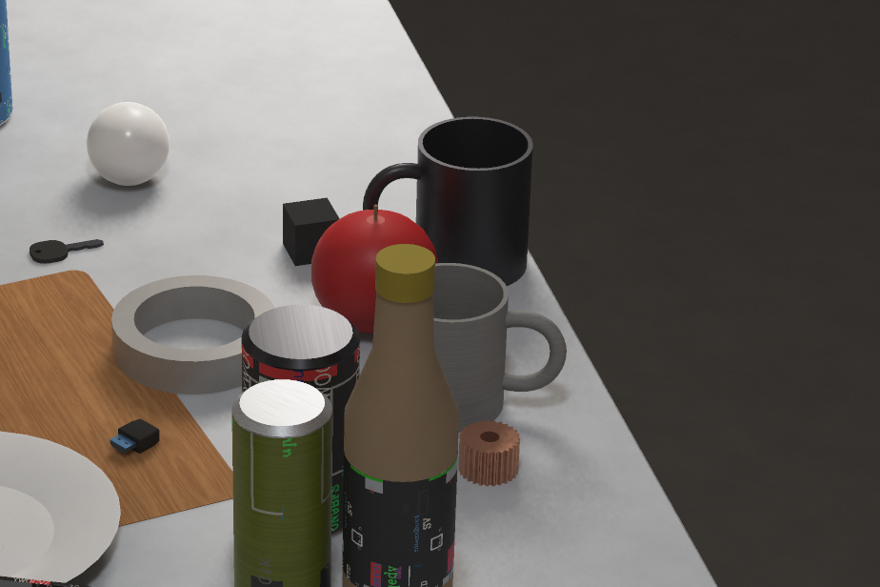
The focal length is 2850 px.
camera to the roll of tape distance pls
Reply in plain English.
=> The roll of tape sits 6 ft from the camera.
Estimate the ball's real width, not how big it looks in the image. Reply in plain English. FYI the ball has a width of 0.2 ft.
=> The physical width of the ball comes out to 0.2 ft.
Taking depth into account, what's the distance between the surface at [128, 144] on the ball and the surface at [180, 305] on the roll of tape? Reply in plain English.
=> The Euclidean distance from the surface at [128, 144] on the ball to the surface at [180, 305] on the roll of tape measures 0.6 ft.
